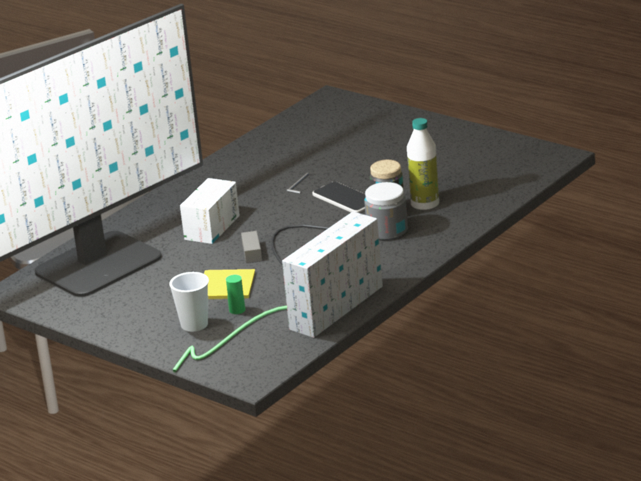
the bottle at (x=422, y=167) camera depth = 4.3 meters
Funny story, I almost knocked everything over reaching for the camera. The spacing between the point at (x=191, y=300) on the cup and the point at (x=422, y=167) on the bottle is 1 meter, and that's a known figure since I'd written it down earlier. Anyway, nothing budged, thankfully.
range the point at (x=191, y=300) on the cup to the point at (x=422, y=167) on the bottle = 1 meter
